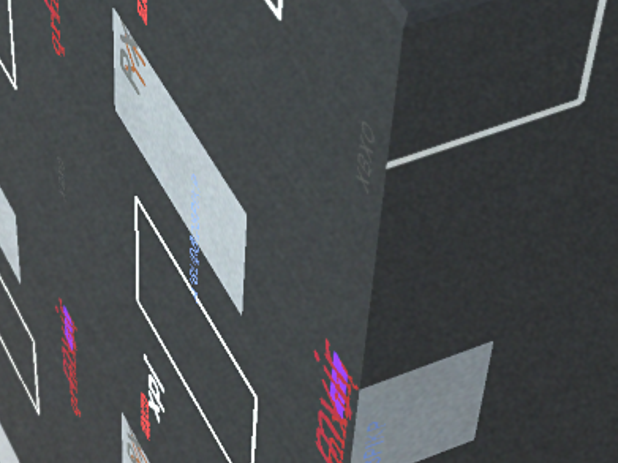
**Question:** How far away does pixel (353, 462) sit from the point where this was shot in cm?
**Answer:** 22.5 centimeters

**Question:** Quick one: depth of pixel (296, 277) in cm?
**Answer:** 22.3 centimeters

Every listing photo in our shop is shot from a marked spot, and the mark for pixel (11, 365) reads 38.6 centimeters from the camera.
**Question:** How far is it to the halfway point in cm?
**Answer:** 19.3 centimeters

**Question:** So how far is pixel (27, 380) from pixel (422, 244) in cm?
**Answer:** 18.7 centimeters

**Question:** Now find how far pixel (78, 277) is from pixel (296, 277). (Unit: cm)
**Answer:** 9.8 centimeters

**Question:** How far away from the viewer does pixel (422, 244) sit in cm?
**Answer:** 20.2 centimeters

